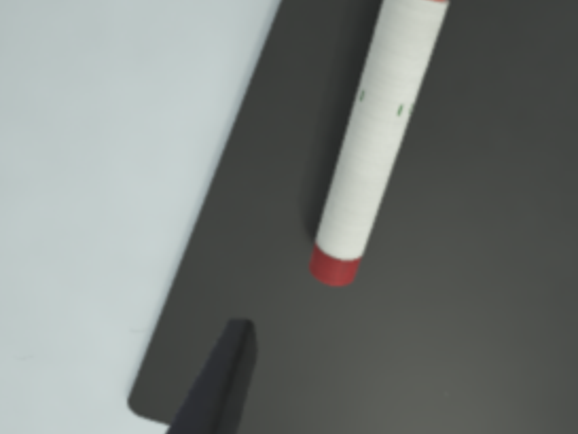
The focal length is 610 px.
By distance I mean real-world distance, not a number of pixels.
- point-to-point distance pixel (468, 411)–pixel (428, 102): 144 mm
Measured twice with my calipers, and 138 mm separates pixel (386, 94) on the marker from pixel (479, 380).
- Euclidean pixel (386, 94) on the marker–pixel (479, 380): 138 mm
